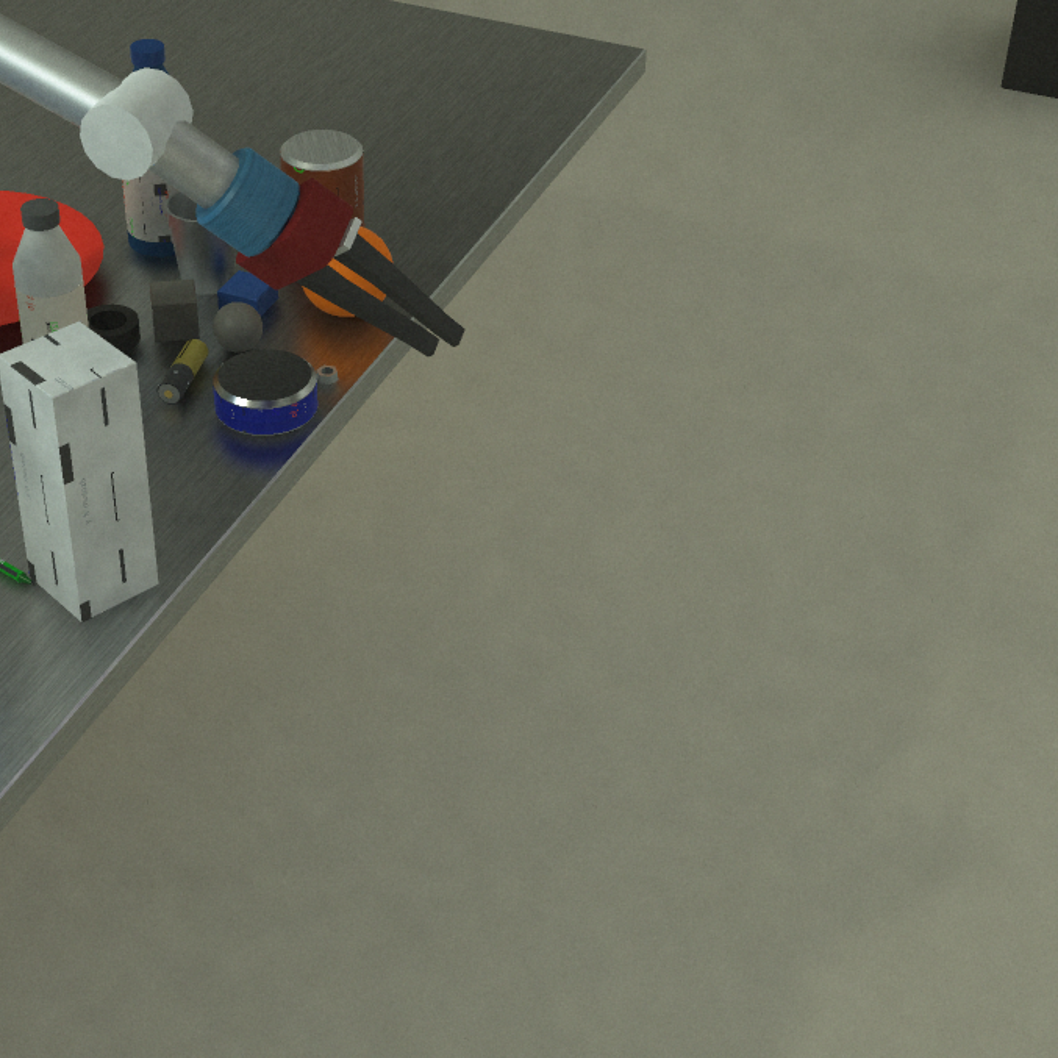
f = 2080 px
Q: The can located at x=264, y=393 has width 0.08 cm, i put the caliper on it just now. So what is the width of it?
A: Roughly 0.08 meters. The 0.08 cm figure must have the wrong number or unit.
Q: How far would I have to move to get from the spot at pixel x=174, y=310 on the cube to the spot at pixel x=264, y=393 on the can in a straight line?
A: About 0.16 meters apart.
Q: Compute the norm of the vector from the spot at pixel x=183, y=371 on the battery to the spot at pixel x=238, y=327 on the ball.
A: Approximately 0.07 meters.
